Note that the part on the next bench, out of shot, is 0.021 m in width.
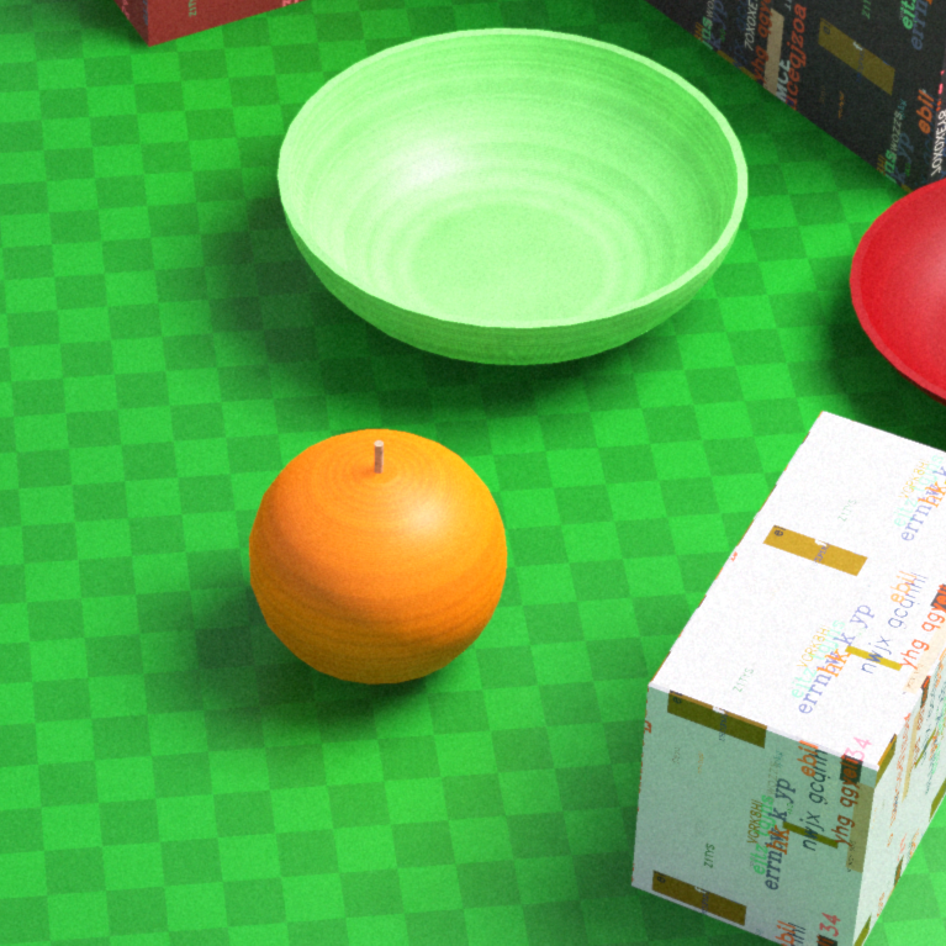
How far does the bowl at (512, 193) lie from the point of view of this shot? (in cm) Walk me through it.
Physical size ≈ 14.1 cm
Endpoints: (281, 196), (746, 196)
Size in the image = 746 - 281 = 465 px
Focal length ≈ 4020 px
Depth = focal length * physical size / size in the image = 4020 * 14.1 / 465 = 121.9 cm
